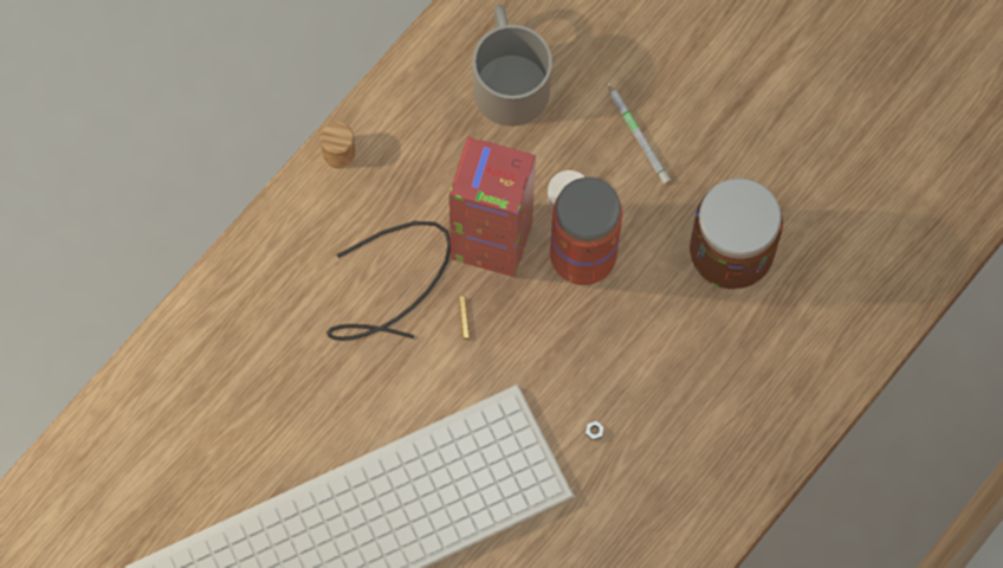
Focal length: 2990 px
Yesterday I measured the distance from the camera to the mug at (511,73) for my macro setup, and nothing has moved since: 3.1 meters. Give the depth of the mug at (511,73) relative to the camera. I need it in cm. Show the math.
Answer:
Depth ≈ 310.0 cm (as stated)
There's nothing to calculate: the depth is 310.0 cm.
